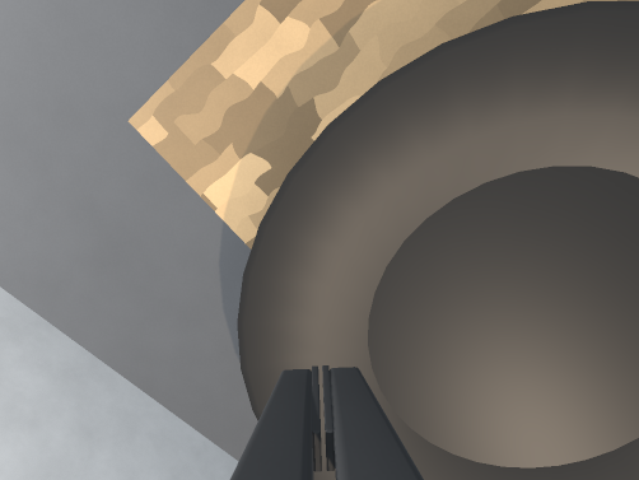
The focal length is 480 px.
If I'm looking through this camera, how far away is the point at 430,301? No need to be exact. 21 cm
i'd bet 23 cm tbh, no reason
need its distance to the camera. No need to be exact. 21 cm
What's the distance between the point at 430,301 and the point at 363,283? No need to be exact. 3 cm
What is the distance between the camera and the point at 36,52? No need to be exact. 18 cm
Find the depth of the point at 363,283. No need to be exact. 20 cm
